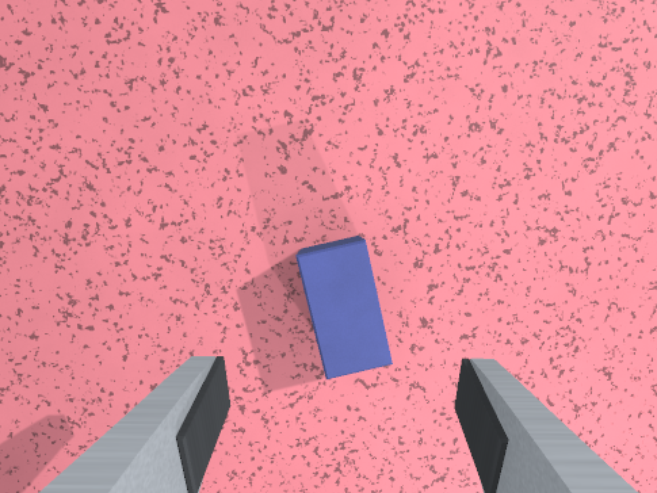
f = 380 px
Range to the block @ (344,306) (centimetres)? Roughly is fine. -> Approx. 20 centimetres.
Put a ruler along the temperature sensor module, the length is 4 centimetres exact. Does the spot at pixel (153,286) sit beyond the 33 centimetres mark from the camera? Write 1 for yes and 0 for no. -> 0
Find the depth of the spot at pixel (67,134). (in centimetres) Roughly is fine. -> Approx. 23 centimetres.
